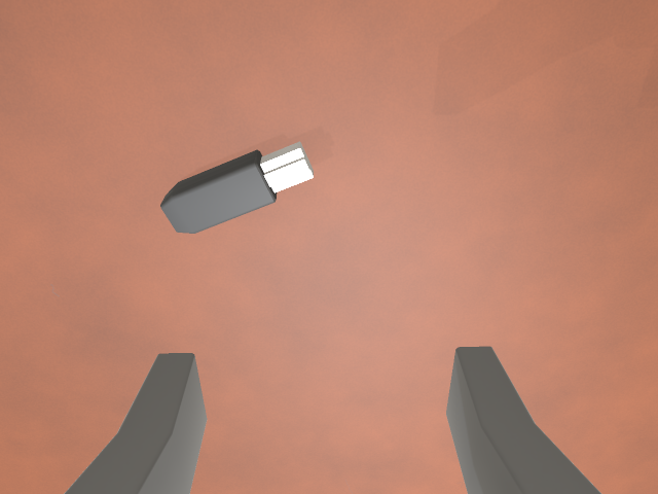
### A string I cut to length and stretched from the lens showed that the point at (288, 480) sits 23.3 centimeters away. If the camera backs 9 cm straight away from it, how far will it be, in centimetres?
32.3 cm.

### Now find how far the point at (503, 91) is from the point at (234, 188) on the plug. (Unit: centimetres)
8.1 cm.

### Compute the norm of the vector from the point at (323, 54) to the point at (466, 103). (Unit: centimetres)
4.3 cm.

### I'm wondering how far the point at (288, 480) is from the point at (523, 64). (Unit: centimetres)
19.3 cm.

